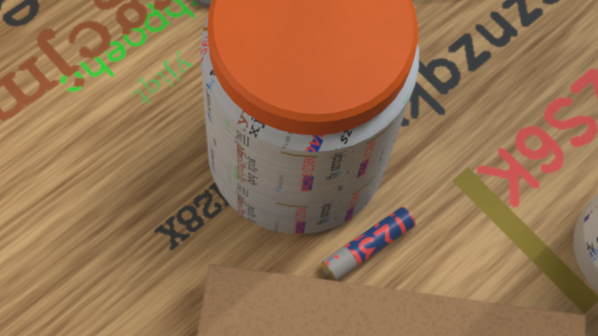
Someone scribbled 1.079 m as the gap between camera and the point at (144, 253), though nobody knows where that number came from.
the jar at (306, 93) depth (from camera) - 0.34 m
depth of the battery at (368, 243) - 0.433 m
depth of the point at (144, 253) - 0.438 m
